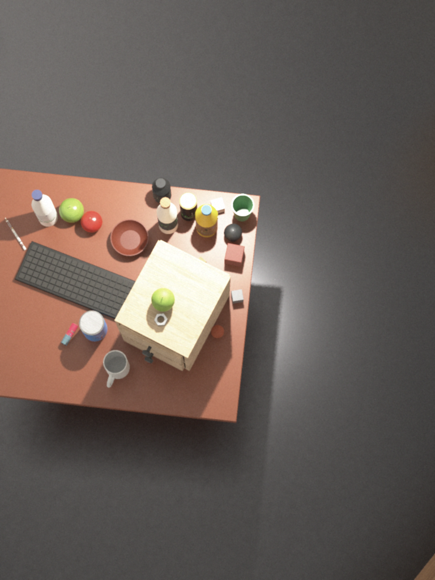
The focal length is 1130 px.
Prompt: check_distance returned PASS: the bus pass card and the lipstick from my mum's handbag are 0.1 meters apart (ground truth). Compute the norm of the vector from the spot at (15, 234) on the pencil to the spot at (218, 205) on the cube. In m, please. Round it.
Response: 0.6 meters

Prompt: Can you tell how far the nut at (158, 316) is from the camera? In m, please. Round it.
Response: 3.2 meters

